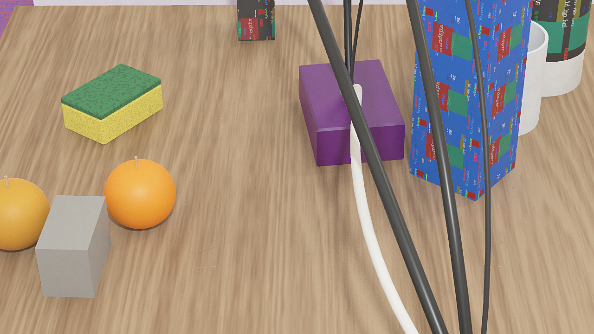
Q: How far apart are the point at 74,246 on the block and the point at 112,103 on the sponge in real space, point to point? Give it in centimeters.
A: About 23.7 cm, straight-line.
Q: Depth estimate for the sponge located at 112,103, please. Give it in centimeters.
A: It's 112.2 cm away.
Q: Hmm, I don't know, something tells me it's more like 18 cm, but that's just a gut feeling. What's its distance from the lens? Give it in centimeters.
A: 112.2 cm.
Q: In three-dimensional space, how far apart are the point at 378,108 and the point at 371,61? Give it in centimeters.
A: Approximately 8.9 cm.
